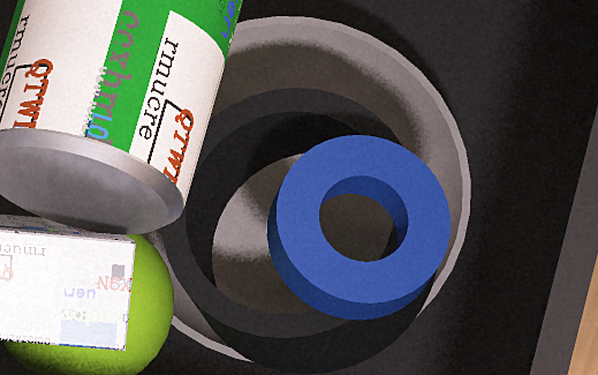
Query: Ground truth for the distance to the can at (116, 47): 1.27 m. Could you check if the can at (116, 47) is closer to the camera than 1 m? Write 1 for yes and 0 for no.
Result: 0
